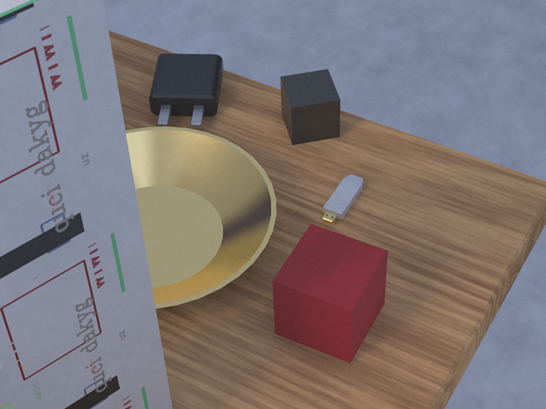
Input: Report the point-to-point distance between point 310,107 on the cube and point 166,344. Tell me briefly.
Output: About 0.185 m apart.
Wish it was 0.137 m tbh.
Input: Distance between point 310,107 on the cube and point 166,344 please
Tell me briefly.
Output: Straight line: 0.185 m.
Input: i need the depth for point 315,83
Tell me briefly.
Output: About 0.716 m.
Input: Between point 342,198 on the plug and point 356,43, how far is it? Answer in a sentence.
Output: I get 1.467 m.
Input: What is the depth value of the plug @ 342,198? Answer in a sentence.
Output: That's 0.68 m.
